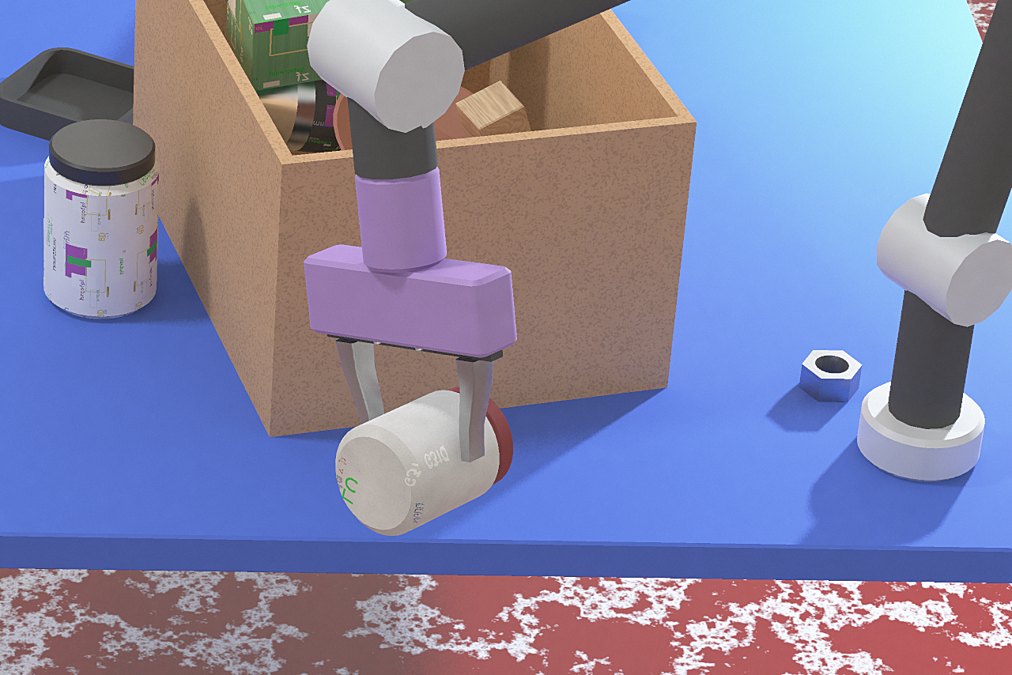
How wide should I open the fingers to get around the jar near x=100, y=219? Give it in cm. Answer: I'd put it at 8 cm.
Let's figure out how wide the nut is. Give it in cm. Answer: It's about 4 cm across.
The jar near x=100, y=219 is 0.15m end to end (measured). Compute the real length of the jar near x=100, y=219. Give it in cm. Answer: 15 cm end to end.
